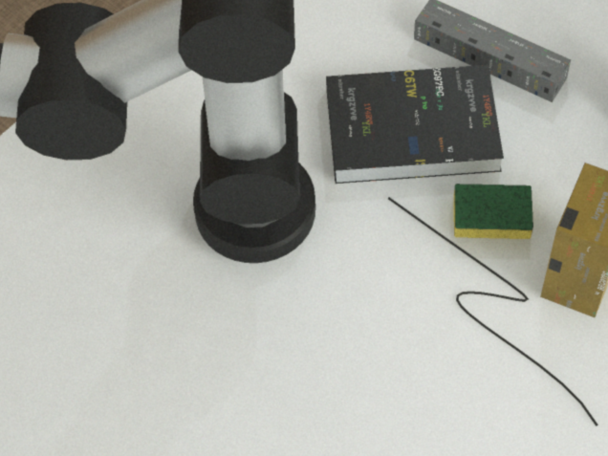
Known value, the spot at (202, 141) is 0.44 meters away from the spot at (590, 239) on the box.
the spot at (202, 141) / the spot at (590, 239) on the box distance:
0.44 meters
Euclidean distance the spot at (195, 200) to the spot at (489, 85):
0.39 meters
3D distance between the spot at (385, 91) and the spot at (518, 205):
0.22 meters
